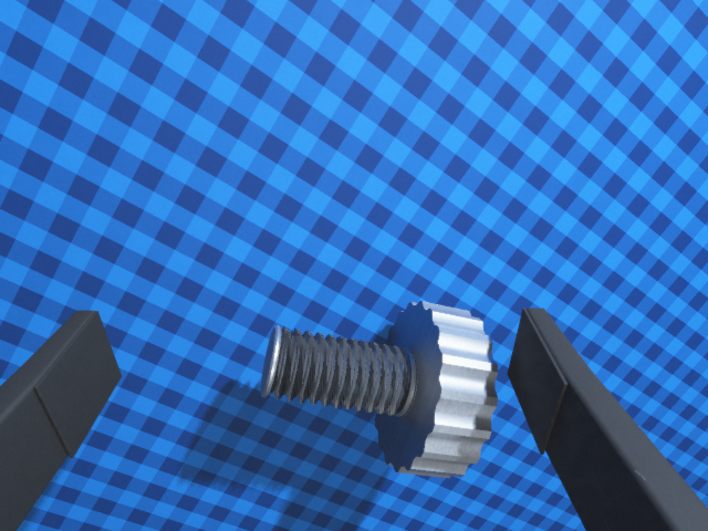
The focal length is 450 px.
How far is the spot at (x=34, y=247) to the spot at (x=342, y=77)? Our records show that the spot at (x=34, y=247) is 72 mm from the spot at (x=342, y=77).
I'll go with the given 72 mm.
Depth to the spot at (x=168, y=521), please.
121 mm.
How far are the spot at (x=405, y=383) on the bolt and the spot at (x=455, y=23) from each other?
Straight line: 74 mm.
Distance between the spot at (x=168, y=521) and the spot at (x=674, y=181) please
I get 158 mm.
